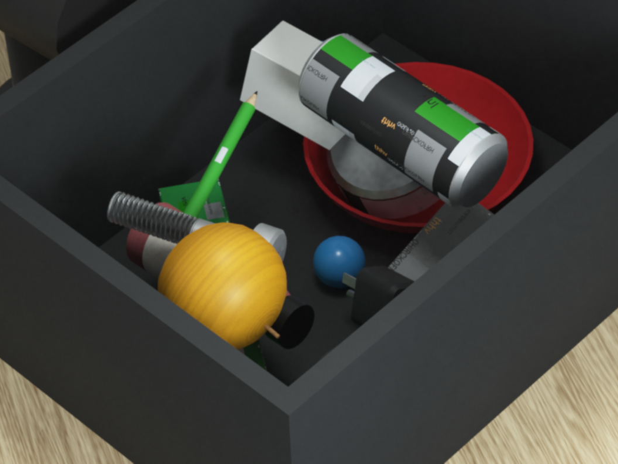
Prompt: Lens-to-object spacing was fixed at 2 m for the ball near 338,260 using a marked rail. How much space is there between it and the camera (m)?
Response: 2 m

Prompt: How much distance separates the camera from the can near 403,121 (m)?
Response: Approximately 1.9 m

